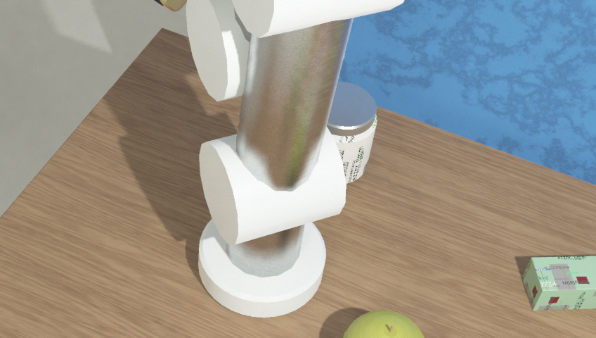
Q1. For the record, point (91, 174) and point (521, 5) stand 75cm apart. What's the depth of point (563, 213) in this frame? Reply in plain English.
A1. The depth is 151.4cm.

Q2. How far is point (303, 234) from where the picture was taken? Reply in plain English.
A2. It's 137.3cm away.

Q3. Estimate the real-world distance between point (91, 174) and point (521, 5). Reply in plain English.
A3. According to the information above, 75cm.

